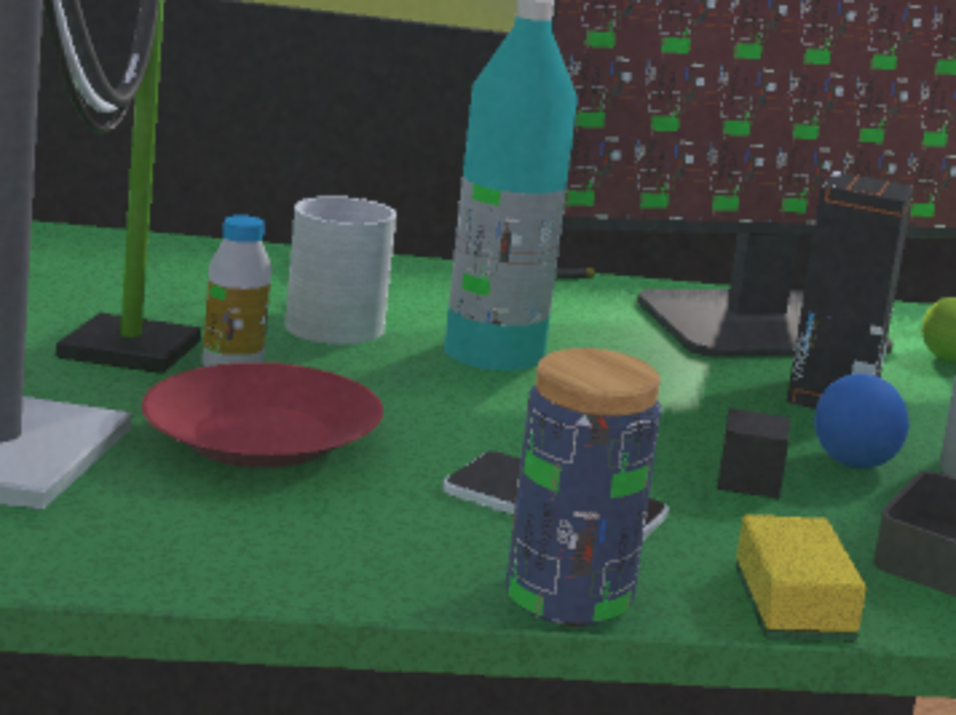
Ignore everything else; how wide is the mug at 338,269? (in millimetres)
around 84 millimeters
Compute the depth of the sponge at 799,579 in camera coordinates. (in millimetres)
around 881 millimeters
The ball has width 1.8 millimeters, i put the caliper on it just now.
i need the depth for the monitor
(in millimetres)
around 1402 millimeters
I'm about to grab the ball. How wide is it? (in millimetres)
That 1.8 millimeters doesn't fit this picture. I'd estimate 69 millimeters.
